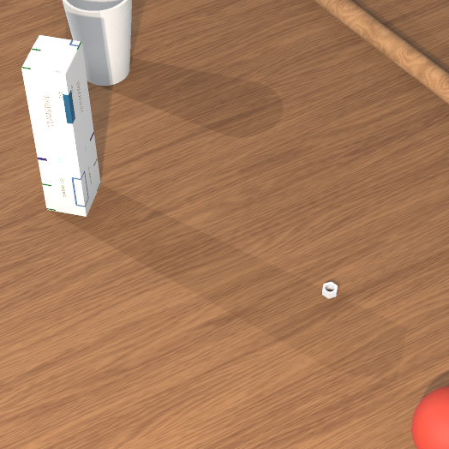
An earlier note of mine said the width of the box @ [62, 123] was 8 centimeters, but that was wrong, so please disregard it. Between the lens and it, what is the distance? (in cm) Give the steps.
Real size ≈ 5.4 cm
Endpoints: (33, 129), (91, 122)
Size in pixels = √((91 - 33)² + (129 - 122)²) = 58 px
Focal length ≈ 1400 px
Depth = focal length × real size / size in pixels = 1400 × 5.4 / 58 = 130.3 cm
